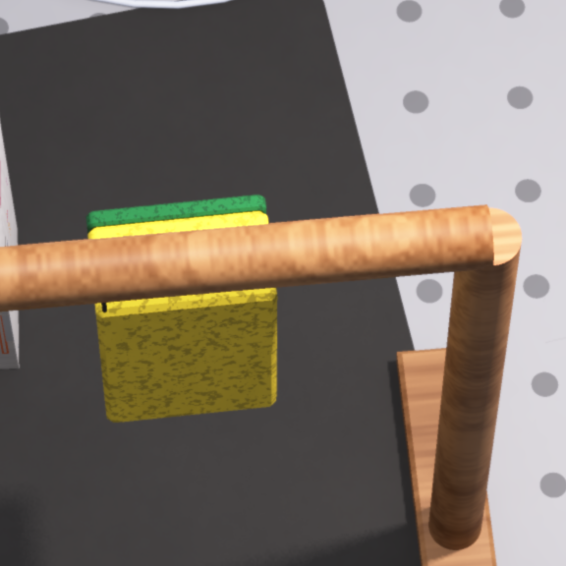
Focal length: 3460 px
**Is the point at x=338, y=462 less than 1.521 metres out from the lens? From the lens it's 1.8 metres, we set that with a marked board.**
No.

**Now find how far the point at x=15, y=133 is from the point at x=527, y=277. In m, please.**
I get 0.289 metres.

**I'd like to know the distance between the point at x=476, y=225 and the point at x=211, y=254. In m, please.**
It comes to 0.112 metres.

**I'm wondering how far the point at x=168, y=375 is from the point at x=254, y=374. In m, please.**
It comes to 0.04 metres.

